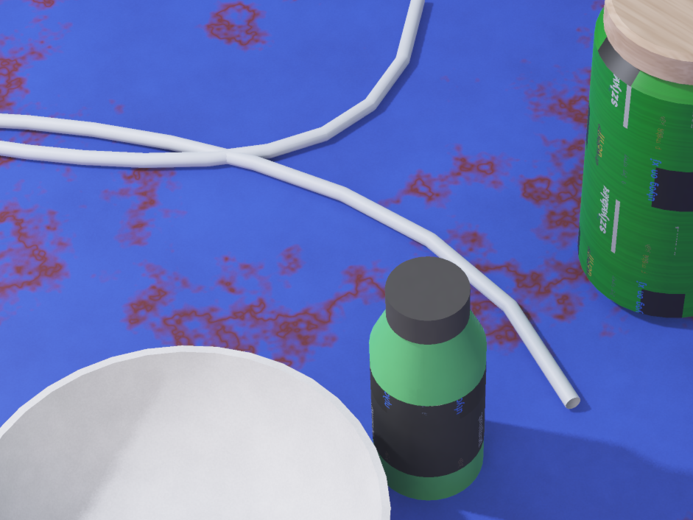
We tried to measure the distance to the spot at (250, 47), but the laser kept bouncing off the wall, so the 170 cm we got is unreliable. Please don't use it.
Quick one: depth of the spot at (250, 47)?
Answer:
around 92.9 cm
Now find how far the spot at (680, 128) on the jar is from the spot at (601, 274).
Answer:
around 9.9 cm
